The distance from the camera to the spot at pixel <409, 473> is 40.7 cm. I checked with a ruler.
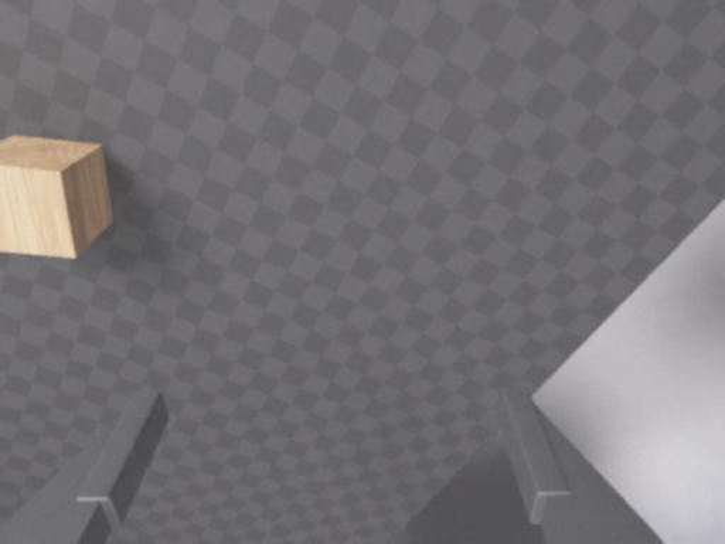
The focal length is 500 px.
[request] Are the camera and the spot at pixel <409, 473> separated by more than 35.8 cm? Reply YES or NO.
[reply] YES
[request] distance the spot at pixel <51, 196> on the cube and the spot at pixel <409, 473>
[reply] 32.3 cm
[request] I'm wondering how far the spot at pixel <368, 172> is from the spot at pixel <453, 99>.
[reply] Straight line: 5.9 cm.
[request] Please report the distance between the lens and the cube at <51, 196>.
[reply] It's 23.5 cm away.
